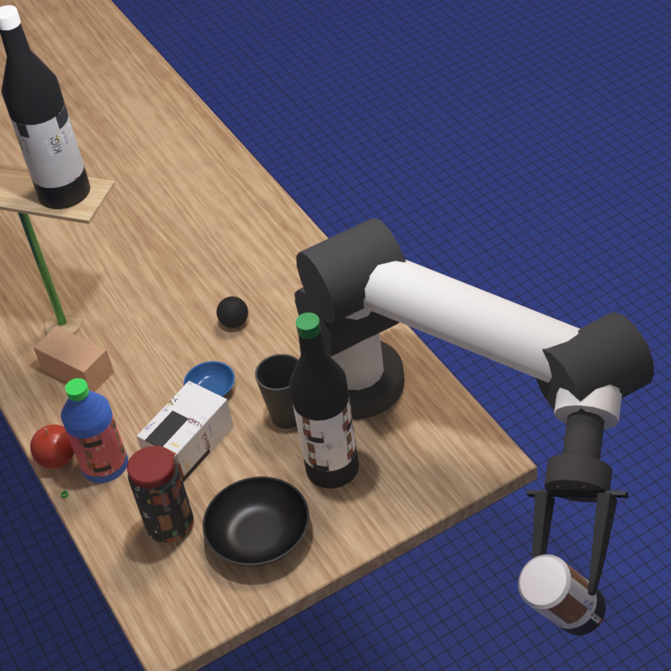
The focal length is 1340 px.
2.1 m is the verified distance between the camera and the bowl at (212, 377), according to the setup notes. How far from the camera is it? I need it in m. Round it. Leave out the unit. 2.1
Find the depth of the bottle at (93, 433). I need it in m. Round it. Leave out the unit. 1.9
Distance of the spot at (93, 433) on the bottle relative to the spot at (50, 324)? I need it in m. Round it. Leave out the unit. 0.4
